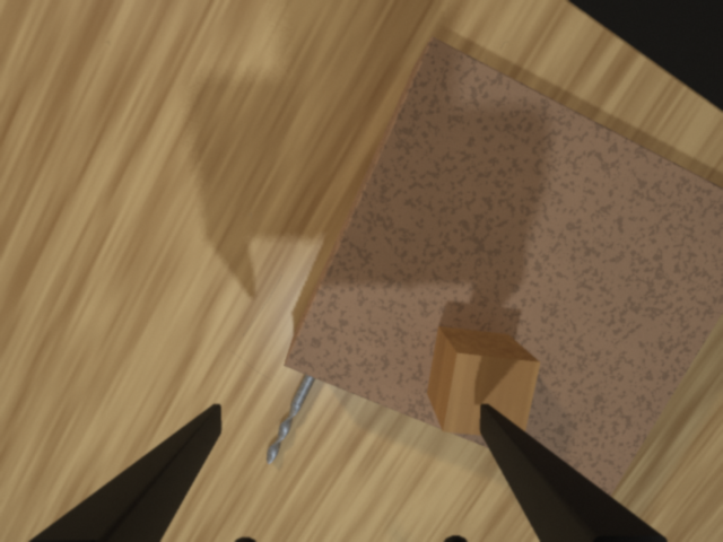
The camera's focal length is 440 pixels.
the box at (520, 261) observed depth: 17.8 cm
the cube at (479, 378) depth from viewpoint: 15.4 cm
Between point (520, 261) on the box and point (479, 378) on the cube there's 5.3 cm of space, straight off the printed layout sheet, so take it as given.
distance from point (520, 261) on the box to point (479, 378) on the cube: 5.3 cm
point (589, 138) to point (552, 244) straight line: 4.3 cm
